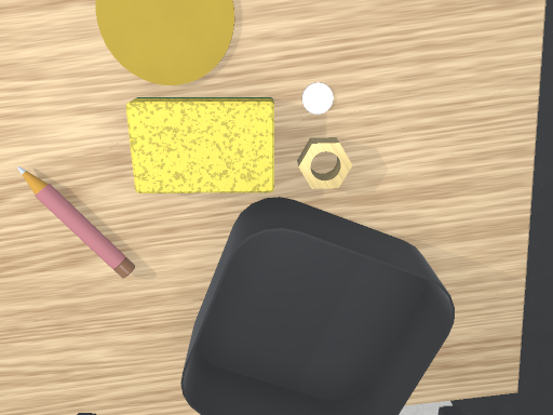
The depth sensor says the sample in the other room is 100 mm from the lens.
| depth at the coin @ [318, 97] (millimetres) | 382 |
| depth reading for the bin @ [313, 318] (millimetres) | 457 |
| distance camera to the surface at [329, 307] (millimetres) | 453 |
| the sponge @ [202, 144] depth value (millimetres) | 367 |
